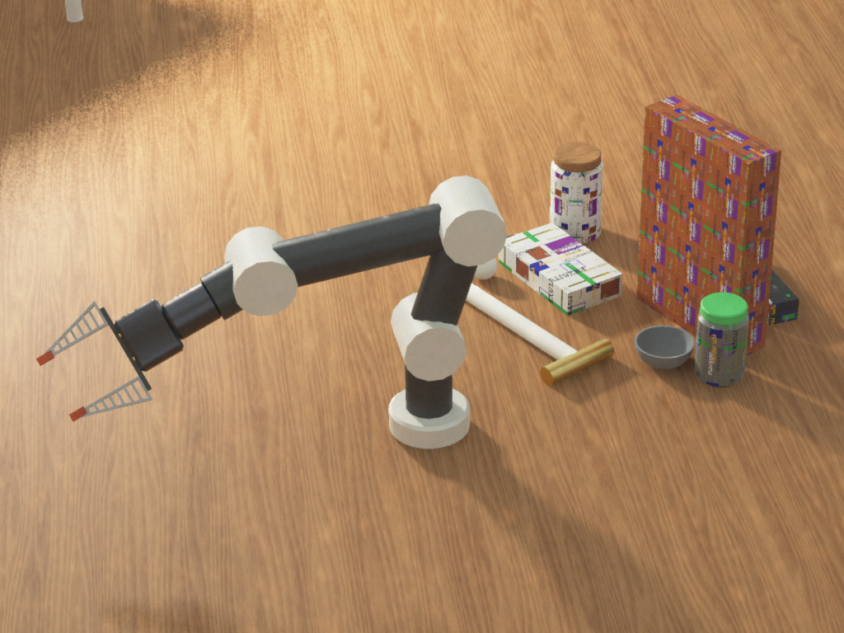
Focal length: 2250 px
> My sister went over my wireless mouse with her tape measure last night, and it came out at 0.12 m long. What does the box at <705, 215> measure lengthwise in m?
0.31
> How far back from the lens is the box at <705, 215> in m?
2.99
